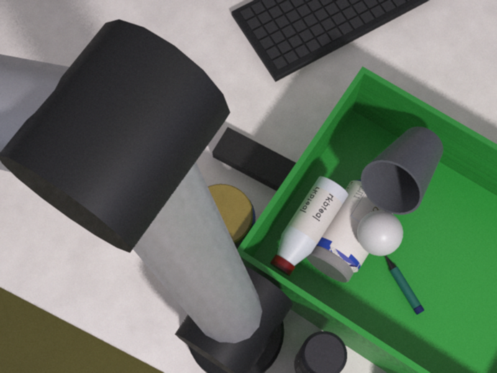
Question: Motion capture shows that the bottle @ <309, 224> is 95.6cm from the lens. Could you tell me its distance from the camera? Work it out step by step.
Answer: Depth ≈ 95.6 cm (from the question)
So the depth is 95.6 cm.
